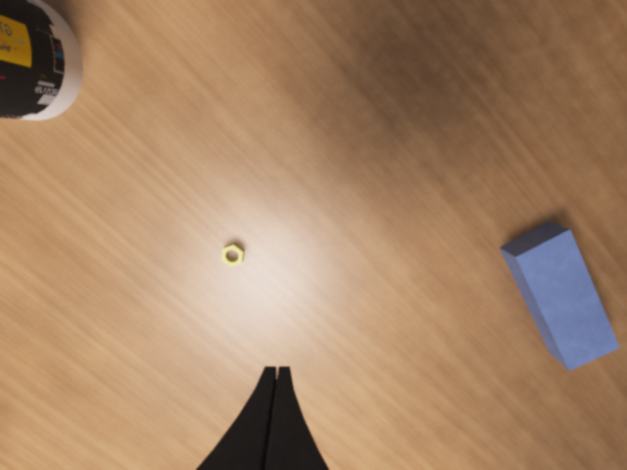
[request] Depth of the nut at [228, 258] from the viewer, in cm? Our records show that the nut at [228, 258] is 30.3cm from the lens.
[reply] 30.3cm from the camera.
